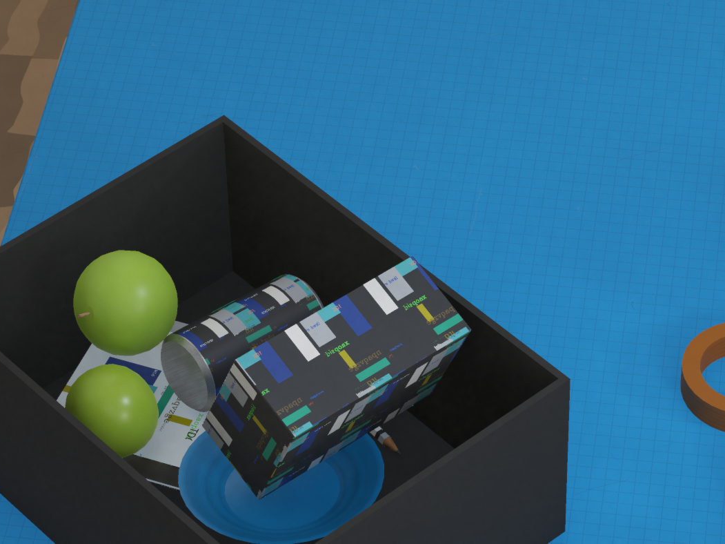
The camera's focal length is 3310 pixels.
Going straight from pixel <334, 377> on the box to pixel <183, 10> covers 0.71 metres.
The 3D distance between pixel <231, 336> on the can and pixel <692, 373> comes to 0.38 metres.
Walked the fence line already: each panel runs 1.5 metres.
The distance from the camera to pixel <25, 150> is 3.94 metres.
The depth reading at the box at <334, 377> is 2.4 metres.
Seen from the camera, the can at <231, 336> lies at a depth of 2.54 metres.
